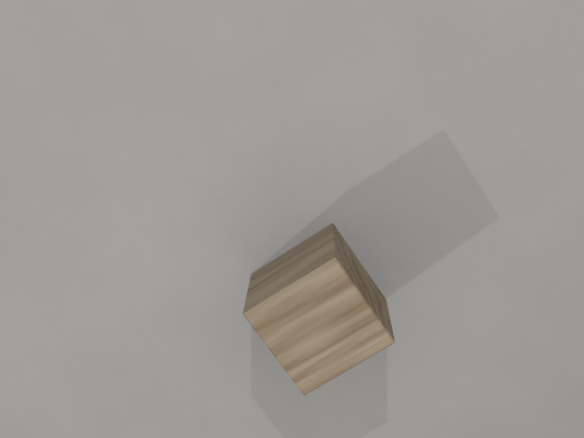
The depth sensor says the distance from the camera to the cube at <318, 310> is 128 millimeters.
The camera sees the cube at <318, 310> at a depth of 128 millimeters.
